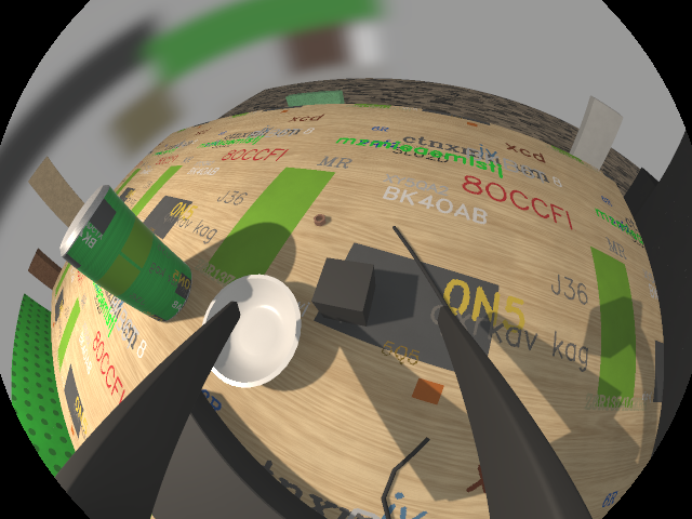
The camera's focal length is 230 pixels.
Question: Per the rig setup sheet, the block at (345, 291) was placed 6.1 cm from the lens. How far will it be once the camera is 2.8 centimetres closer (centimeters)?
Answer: 3.3 centimetres

